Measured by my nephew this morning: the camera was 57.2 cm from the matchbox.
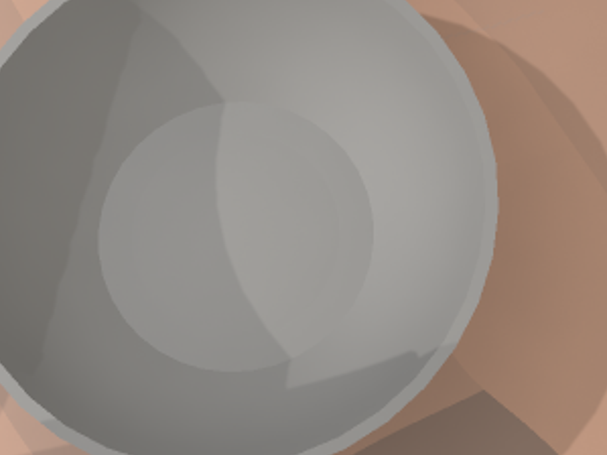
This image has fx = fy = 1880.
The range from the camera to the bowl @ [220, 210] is 46.9 cm.
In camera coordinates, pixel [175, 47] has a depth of 46.9 cm.
